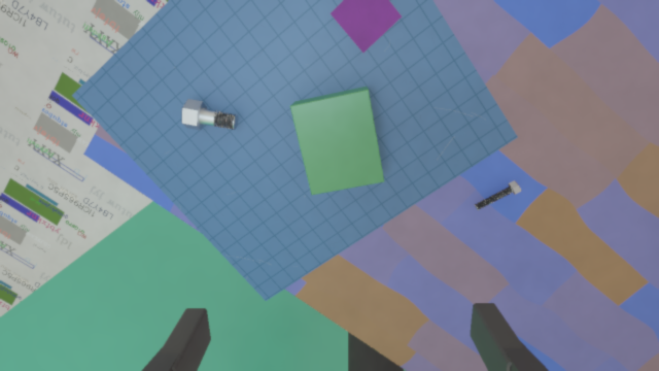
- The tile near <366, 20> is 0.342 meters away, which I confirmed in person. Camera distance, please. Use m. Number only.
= 0.342
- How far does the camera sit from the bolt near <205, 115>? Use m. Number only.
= 0.36
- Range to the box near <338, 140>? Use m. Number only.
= 0.346
